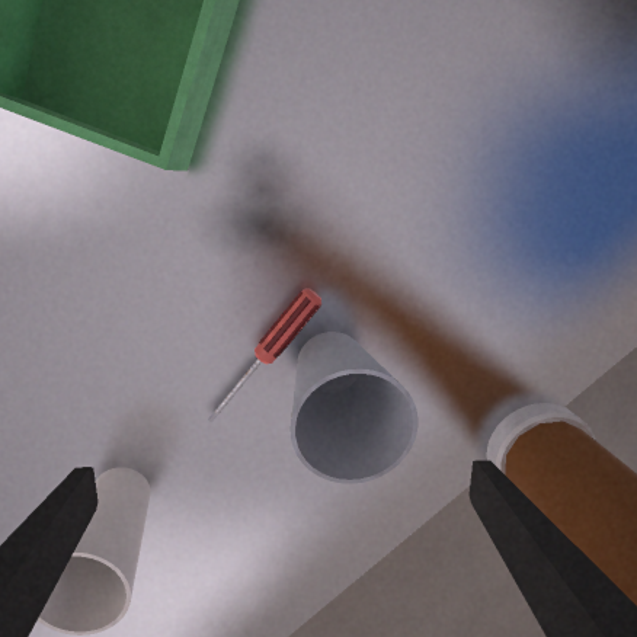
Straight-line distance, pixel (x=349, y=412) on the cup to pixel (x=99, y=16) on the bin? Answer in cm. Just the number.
32.4

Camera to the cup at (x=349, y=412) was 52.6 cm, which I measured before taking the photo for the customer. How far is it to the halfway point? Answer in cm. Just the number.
26.3

